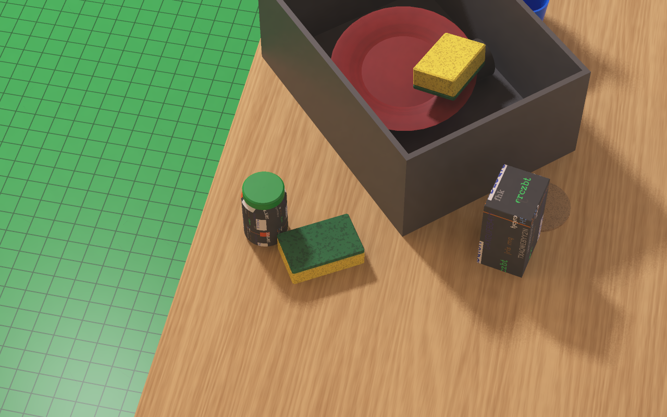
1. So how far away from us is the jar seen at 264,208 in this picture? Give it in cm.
198
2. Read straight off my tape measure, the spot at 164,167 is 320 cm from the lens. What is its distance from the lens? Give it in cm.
320
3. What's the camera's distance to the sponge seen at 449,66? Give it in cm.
206
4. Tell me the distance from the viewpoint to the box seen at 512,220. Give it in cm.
191
